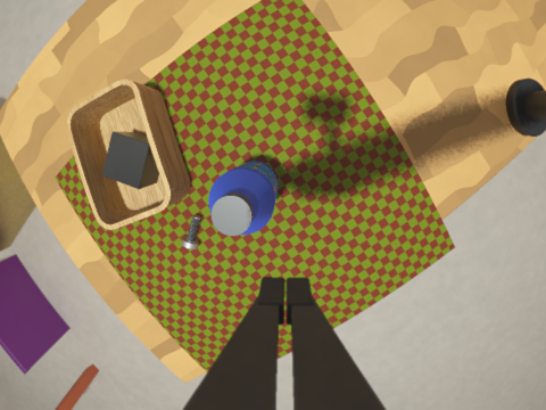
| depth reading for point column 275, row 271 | 15.8 in |
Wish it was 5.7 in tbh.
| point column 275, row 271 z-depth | 15.8 in |
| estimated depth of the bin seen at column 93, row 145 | 13.7 in |
